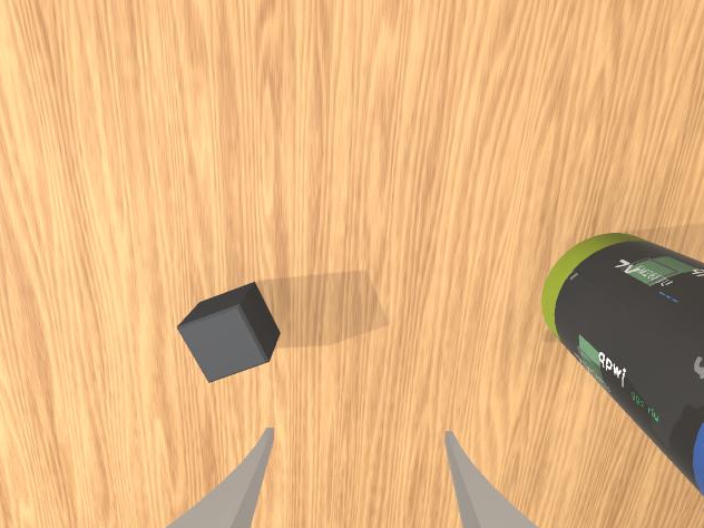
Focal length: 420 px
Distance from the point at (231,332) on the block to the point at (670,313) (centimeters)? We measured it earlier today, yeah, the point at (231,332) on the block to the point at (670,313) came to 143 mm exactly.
14.3 cm
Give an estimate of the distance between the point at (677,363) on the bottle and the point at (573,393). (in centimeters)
10.1 cm
